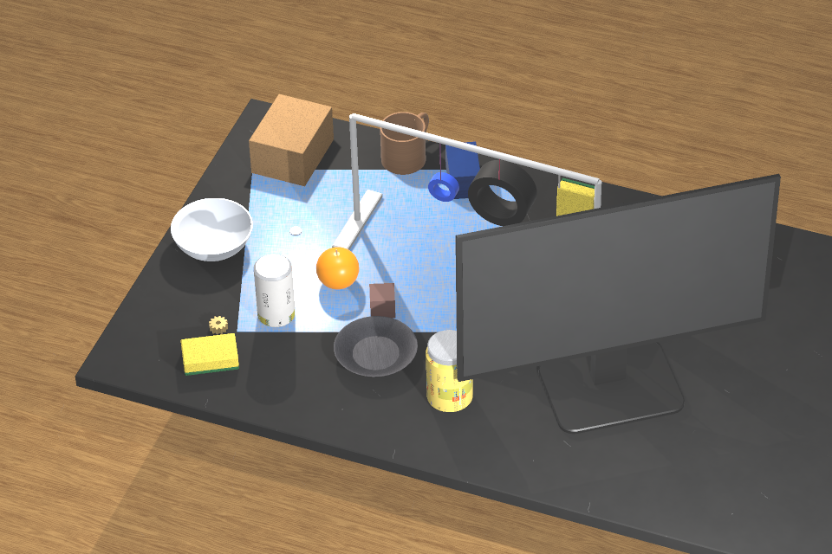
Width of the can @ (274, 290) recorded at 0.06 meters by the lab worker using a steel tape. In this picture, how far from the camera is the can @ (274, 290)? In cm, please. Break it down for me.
Actual span ≈ 6.0 cm, as given
Edge pixels: (256, 292), (293, 289)
Span in the image = sqrt((293 - 256)^2 + (292 - 289)^2) = 37 px
Focal length ≈ 2660 px
Depth = focal length * actual span / span in the image = 2660 * 6.0 / 37 = 431.4 cm
